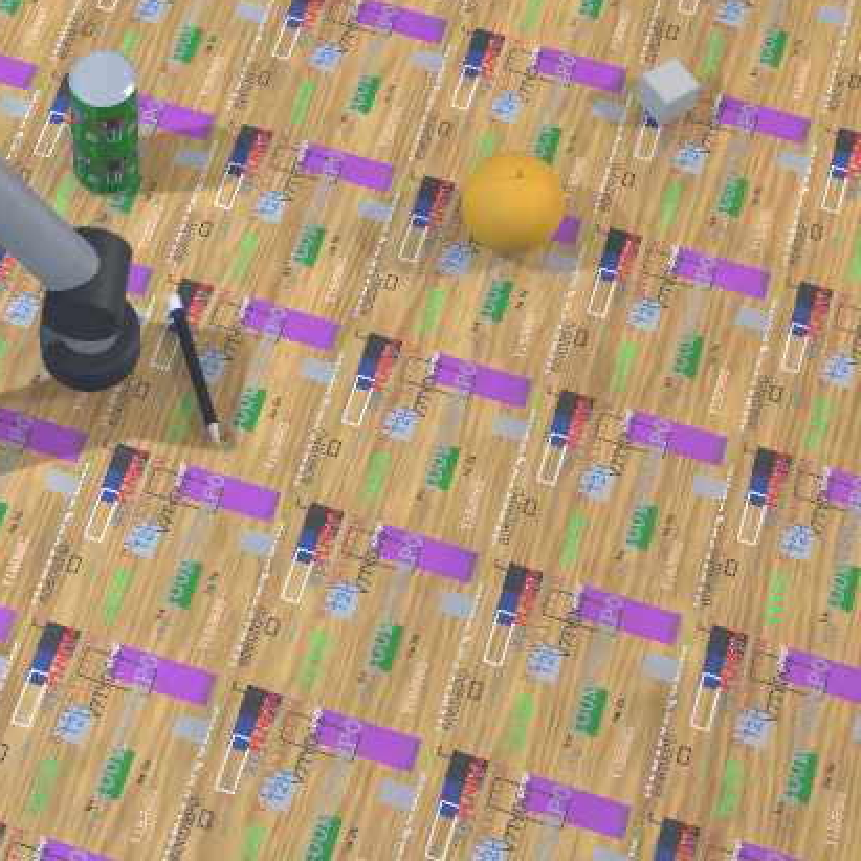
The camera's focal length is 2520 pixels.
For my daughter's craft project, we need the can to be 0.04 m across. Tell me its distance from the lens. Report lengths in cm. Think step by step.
Physical span ≈ 5.1 cm
Endpoints: (72, 122), (137, 122)
Span in the image = 137 - 72 = 65 px
Distance from the camera = focal length × physical span / span in the image = 2520 × 5.1 / 65 = 197.7 cm
